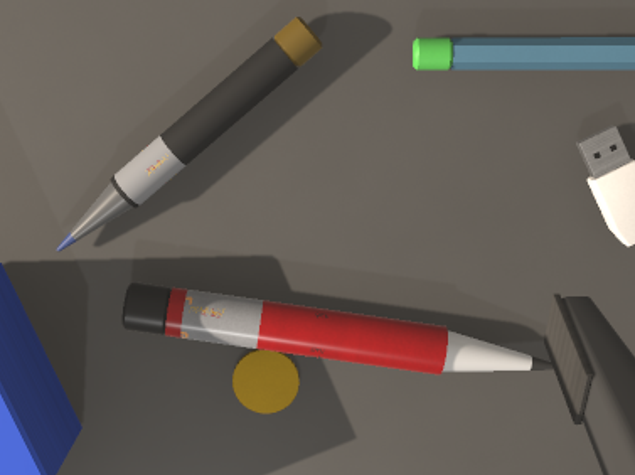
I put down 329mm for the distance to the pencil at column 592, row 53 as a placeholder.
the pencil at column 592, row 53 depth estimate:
305mm
